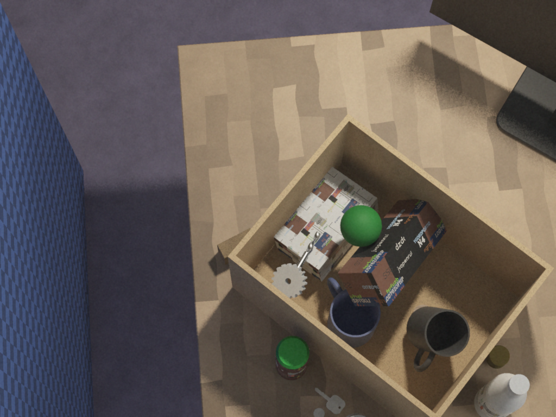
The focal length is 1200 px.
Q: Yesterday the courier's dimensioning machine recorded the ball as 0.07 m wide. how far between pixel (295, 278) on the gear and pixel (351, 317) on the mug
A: 0.15 m
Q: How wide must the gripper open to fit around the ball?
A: 0.07 m
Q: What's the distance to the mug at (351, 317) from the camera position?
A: 2.19 m
